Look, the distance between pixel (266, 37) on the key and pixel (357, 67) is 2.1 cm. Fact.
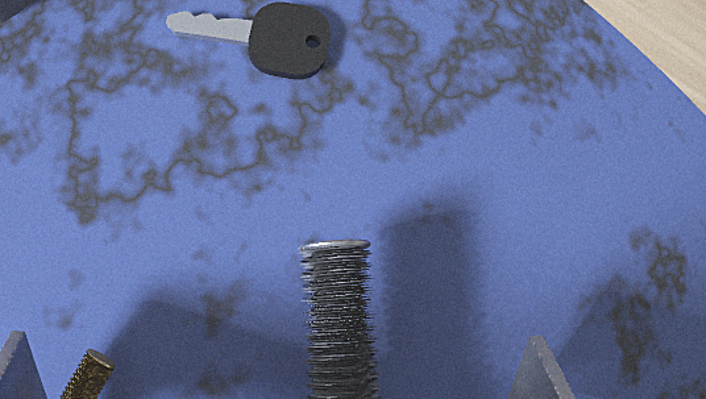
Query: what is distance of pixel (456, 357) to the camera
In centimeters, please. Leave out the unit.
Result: 11.5
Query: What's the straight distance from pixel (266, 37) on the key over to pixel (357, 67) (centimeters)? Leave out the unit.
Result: 2.1
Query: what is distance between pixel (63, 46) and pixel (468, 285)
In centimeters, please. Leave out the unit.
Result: 10.4
